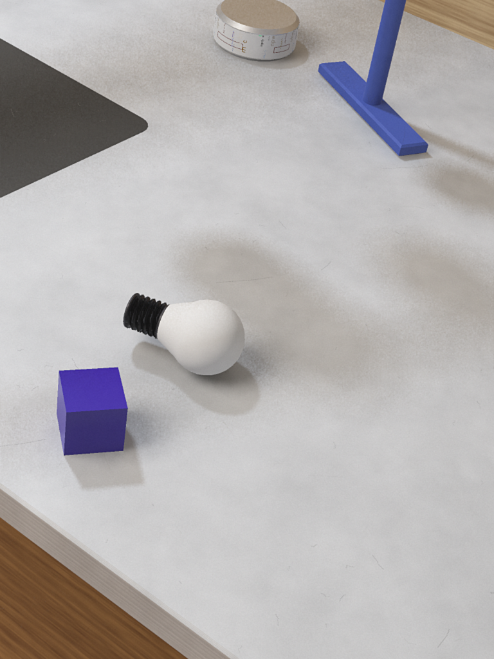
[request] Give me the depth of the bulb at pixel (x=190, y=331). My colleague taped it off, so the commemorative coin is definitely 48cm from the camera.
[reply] 75.3cm
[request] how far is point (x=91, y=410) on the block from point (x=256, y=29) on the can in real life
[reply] 56.8cm
